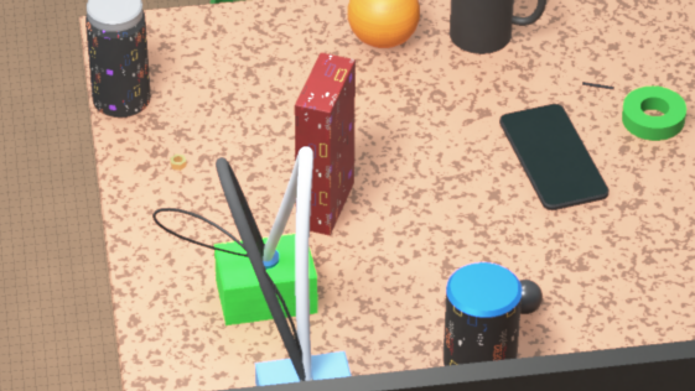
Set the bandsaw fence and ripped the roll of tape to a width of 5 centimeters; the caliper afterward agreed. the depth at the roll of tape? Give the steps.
Physical span ≈ 5.0 cm (as stated)
Edges: (622, 113), (685, 113)
Span in the image = 685 - 622 = 63 px
Focal length ≈ 2570 px
Distance = focal length · physical span / span in the image = 2570 · 5.0 / 63 = 204.0 cm
